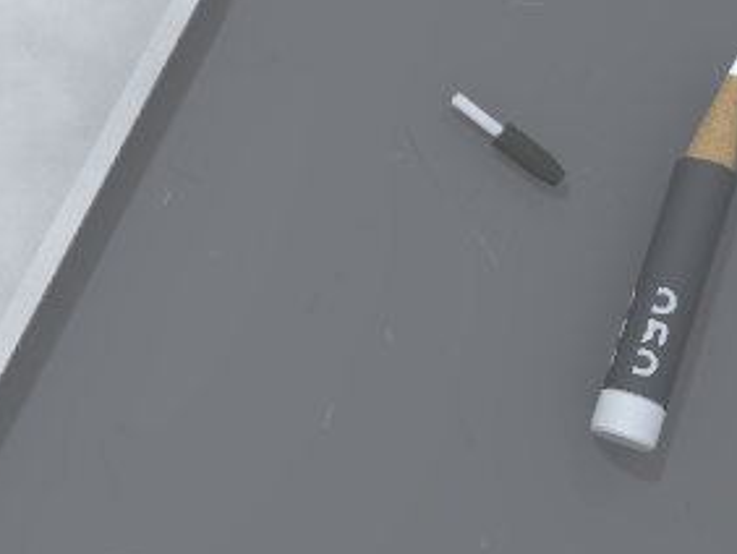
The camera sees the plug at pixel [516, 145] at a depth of 39.8 cm.
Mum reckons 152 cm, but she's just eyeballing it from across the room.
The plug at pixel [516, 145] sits 39.8 cm from the camera.
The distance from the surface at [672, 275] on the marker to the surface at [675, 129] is 5.3 cm.
